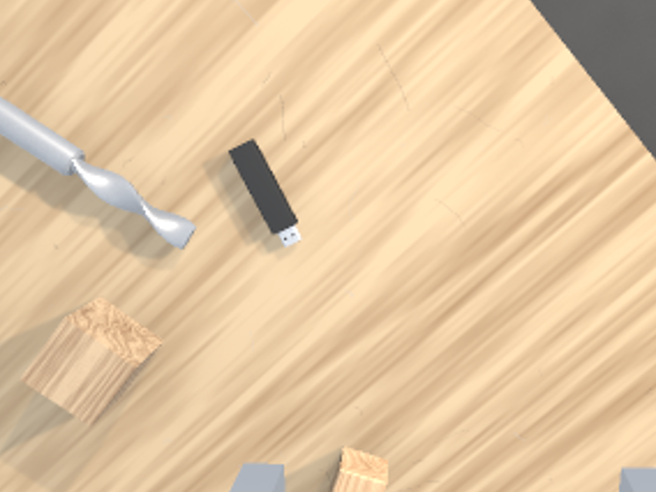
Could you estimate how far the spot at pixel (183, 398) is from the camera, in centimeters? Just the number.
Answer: 31.5
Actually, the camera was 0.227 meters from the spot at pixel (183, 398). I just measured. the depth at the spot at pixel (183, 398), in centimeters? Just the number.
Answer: 22.7
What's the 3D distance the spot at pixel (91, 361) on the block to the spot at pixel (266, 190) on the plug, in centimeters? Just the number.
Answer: 7.1
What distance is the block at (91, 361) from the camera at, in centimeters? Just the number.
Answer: 20.1
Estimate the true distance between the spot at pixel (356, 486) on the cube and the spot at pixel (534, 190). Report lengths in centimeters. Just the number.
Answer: 11
